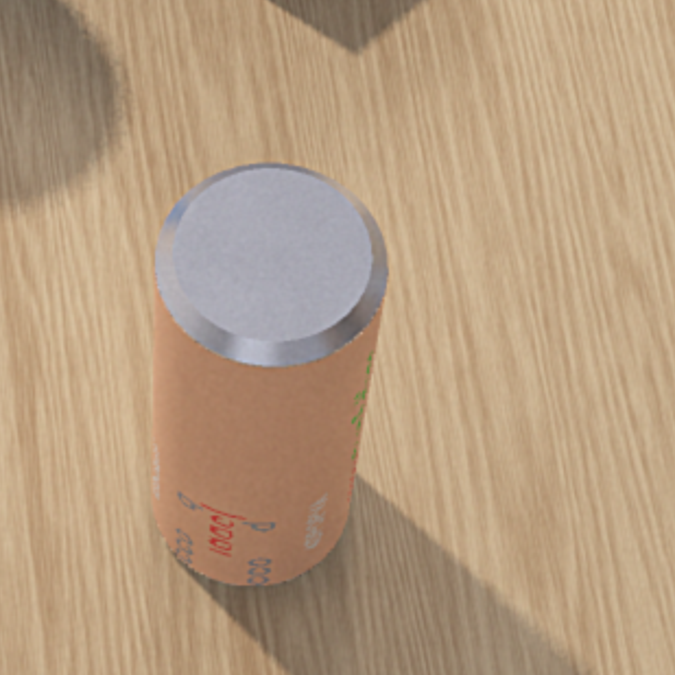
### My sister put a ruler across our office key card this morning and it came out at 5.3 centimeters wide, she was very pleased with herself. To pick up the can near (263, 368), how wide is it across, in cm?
The true width of the can near (263, 368) is 5.1 centimeters.

